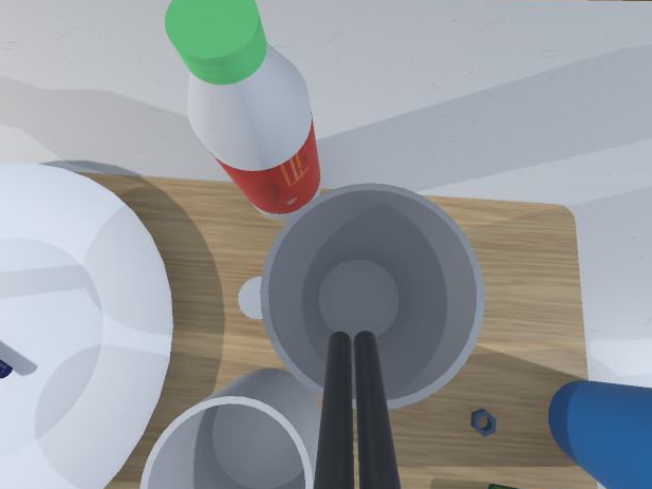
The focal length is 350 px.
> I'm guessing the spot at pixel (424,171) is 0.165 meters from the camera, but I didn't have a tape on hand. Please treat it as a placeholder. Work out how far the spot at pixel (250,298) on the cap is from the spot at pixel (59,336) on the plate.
About 0.131 meters.
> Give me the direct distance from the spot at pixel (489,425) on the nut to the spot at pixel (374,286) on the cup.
About 0.11 meters.
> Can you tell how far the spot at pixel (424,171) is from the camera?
About 0.256 meters.
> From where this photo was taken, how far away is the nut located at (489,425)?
About 0.216 meters.
